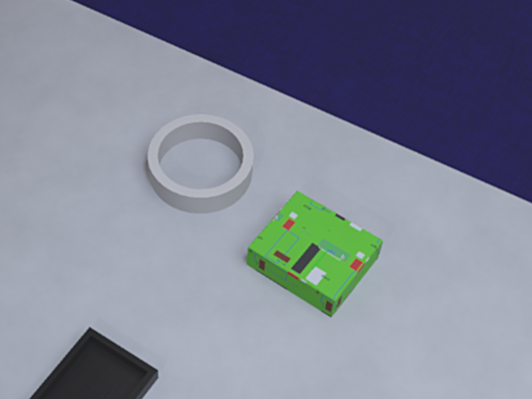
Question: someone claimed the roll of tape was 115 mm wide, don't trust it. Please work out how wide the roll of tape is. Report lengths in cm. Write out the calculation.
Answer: Distance from the camera ~ 86.6 cm
Edge pixels: (148, 163), (251, 163)
Size in the image = 251 - 148 = 103 px
Focal length ~ 980 px
Physical size = distance from the camera * size in the image / focal length = 86.6 * 103 / 980 = 9.1 cm
